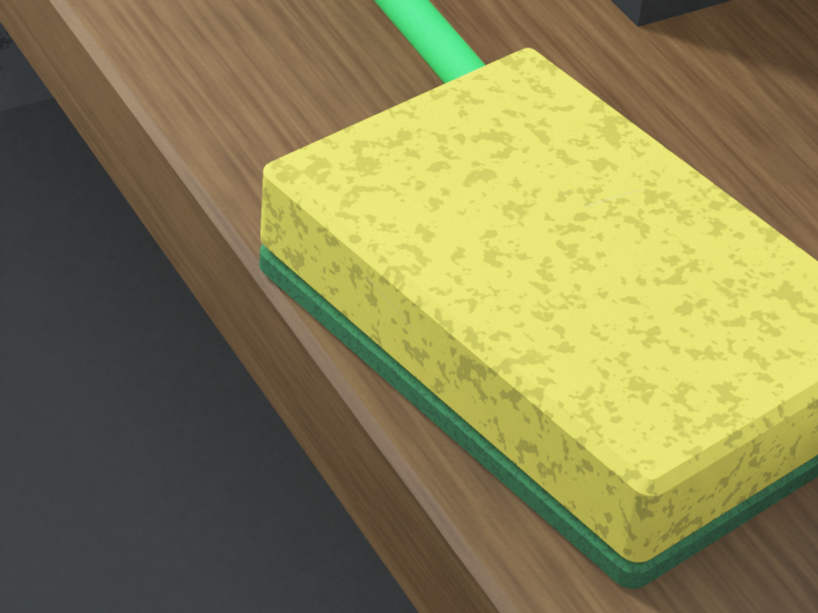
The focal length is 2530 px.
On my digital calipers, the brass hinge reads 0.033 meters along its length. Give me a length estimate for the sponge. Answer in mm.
roughly 110 mm
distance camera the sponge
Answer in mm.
roughly 458 mm
